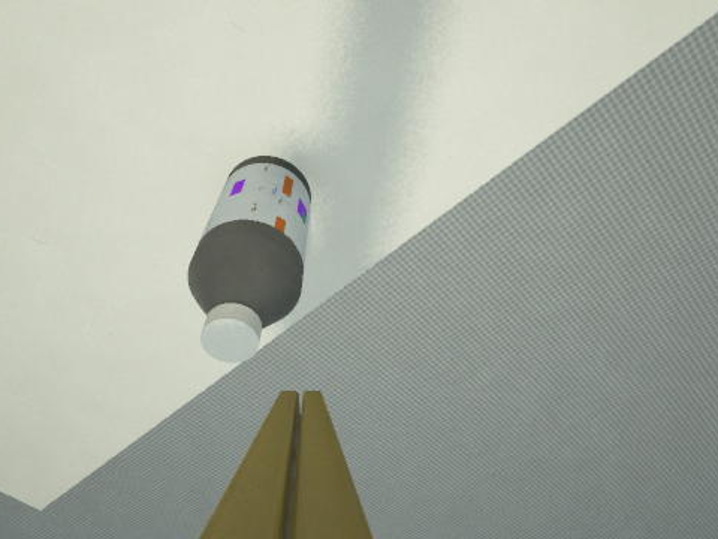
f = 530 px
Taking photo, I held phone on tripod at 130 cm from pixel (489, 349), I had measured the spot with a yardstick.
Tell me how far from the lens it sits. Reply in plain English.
Relative to the camera, pixel (489, 349) sits at a depth of 130 cm.
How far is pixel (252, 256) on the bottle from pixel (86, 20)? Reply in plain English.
A straight line from pixel (252, 256) on the bottle to pixel (86, 20) would be 16.1 cm long.
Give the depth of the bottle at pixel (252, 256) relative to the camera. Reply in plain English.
The camera is separated from the bottle at pixel (252, 256) by 23.1 cm.
